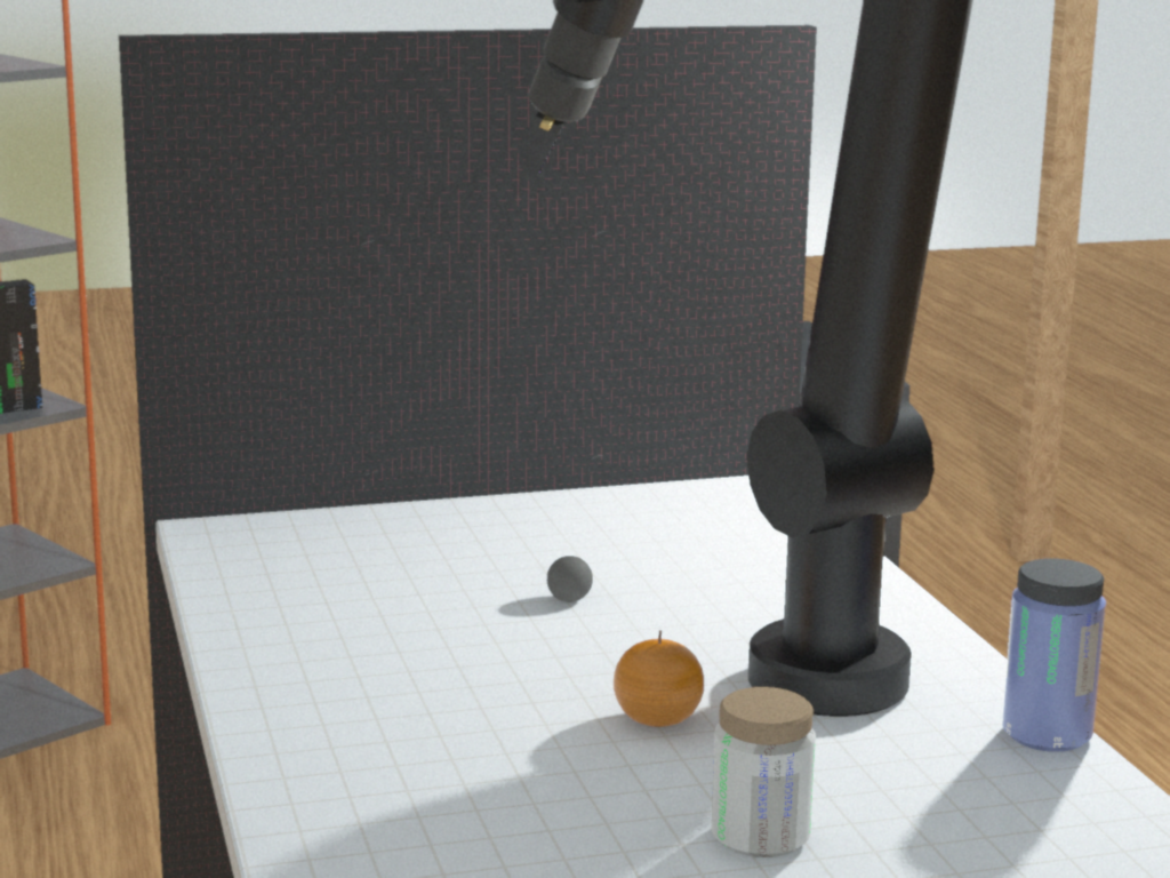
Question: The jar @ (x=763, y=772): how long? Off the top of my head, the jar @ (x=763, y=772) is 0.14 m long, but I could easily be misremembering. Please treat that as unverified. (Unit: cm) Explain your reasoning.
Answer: Distance from the camera ≈ 132.7 cm
Edge pixels: (760, 857), (766, 688)
Size in the image = sqrt((766 - 760)^2 + (857 - 688)^2) = 169 px
Focal length ≈ 2050 px
True size = distance from the camera * size in the image / focal length = 132.7 * 169 / 2050 = 10.9 cm
